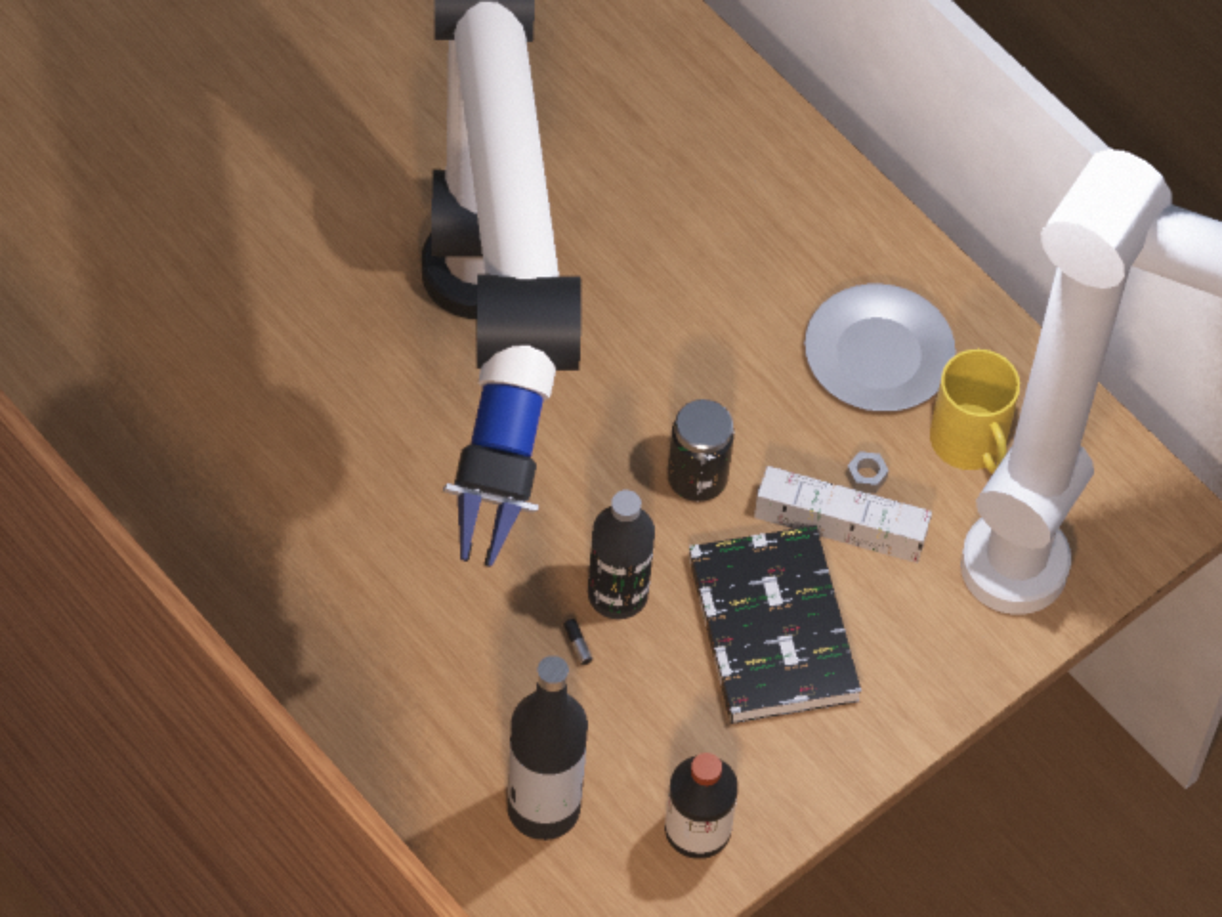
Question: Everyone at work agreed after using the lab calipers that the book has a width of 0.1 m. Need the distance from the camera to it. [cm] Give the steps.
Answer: Real size ~ 10.0 cm, as given
Edges: (711, 640), (838, 607)
Size in pixels = sqrt((838 - 711)**2 + (640 - 607)**2) = 131 px
Focal length ~ 4100 px
Distance from the camera = focal length * real size / size in pixels = 4100 * 10.0 / 131 = 313.0 cm
